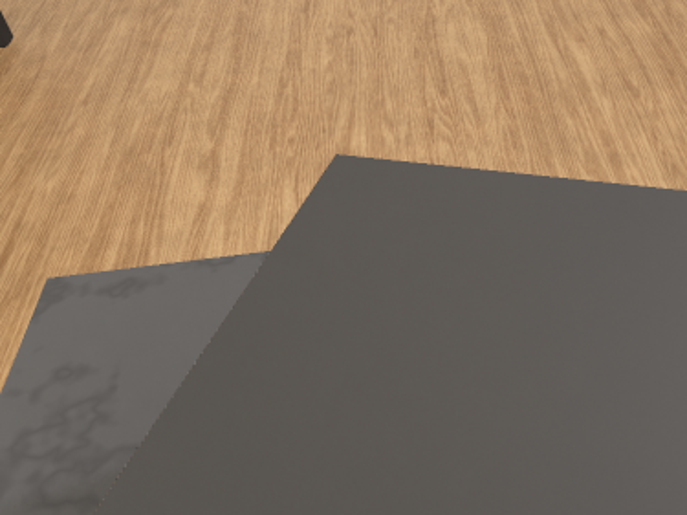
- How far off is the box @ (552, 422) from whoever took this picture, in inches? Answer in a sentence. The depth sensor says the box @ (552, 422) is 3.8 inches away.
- The distance between the lens and the box @ (552, 422) is 3.8 inches.
